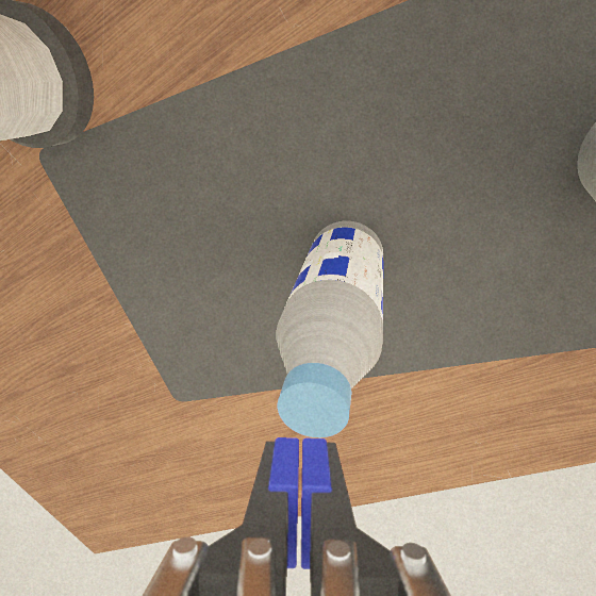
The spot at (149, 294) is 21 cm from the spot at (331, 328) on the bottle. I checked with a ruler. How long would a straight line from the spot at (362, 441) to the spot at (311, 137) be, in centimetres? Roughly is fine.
26
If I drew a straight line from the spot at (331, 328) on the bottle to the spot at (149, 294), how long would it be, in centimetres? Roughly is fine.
21
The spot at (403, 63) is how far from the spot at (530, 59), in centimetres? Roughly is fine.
6
